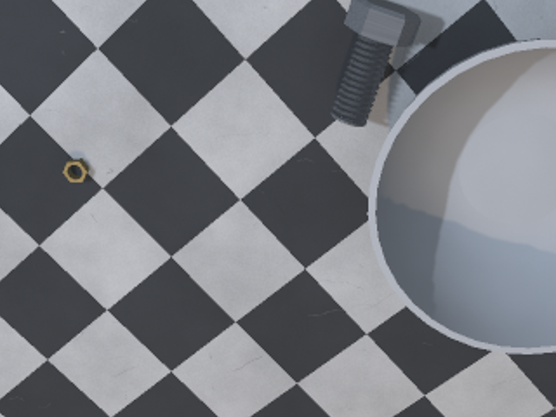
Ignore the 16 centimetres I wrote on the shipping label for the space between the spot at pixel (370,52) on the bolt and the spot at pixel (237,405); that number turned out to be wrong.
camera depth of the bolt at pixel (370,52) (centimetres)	35.8
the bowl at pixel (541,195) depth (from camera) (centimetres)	38.7
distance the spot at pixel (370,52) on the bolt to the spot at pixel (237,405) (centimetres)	19.3
